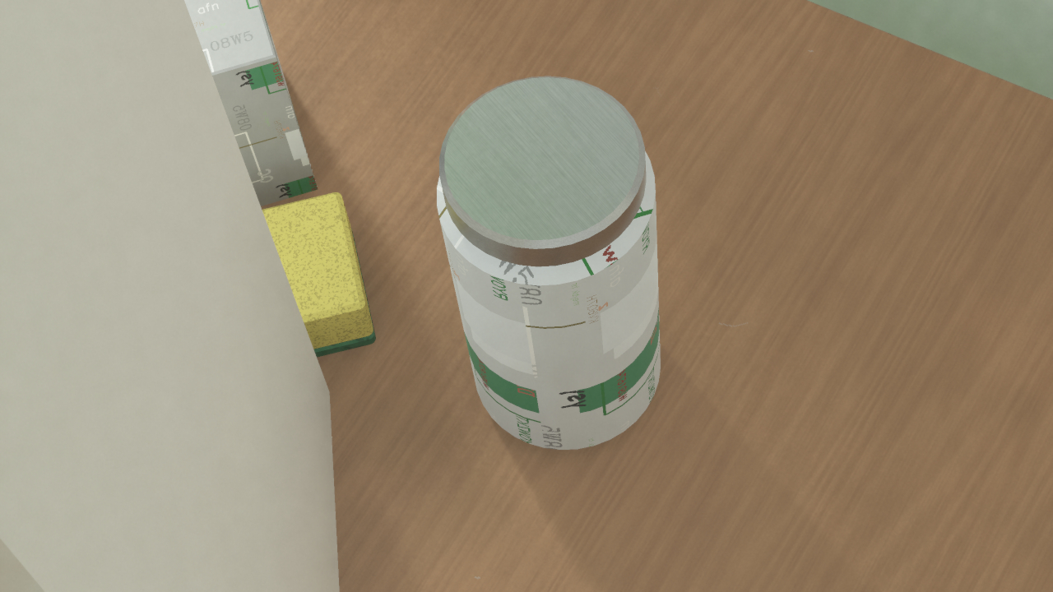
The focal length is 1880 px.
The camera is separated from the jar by 0.594 m.
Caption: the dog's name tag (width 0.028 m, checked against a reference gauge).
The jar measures 0.07 m across.
